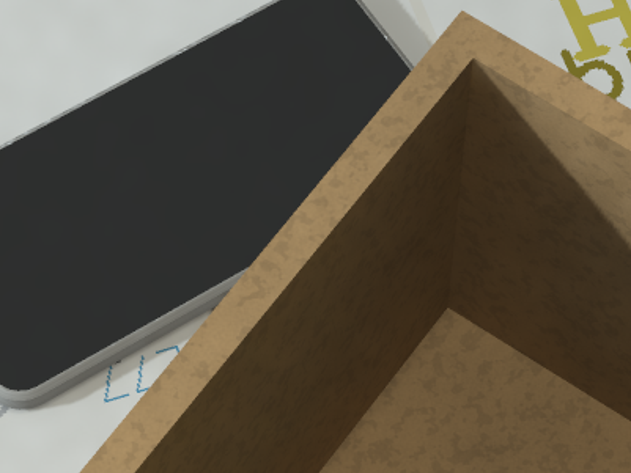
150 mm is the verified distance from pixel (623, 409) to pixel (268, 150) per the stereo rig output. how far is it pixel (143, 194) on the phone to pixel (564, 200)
174 mm
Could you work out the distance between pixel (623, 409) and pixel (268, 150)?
150 mm
